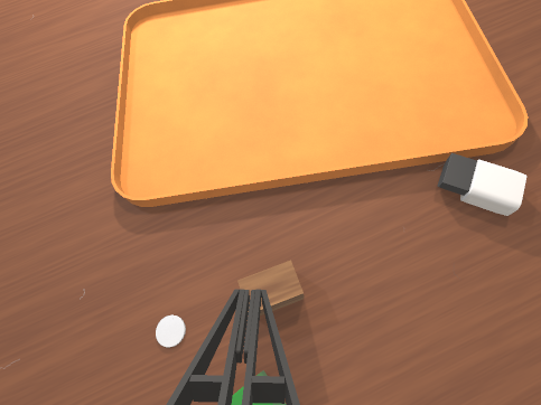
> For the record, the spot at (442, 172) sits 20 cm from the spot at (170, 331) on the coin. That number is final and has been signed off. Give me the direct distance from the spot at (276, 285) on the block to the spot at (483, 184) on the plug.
14.1 cm.
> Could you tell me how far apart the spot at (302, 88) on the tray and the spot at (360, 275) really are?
15 cm.
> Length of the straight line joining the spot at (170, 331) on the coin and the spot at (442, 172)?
20 cm.
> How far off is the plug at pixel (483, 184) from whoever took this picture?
19.7 cm.
